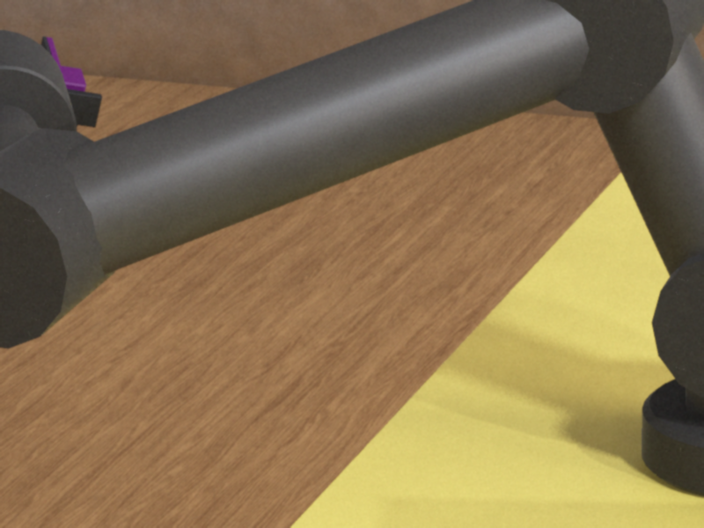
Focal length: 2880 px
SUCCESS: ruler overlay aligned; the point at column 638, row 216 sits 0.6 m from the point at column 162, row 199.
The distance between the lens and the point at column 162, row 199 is 1.4 m.
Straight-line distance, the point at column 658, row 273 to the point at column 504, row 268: 2.3 m.
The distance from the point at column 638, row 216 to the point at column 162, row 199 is 0.6 m.
